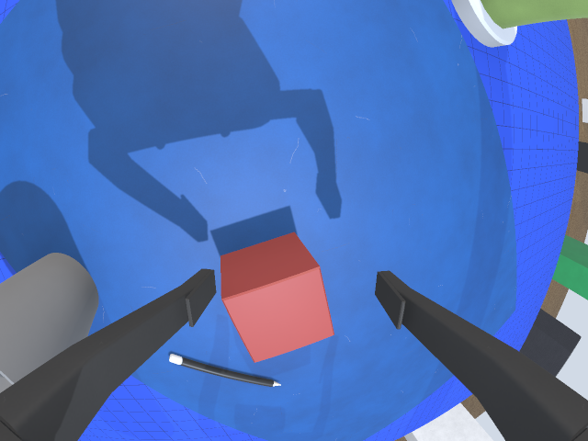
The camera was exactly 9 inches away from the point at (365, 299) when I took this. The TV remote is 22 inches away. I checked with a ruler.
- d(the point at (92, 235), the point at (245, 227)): 5 inches
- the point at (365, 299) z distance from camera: 9 inches
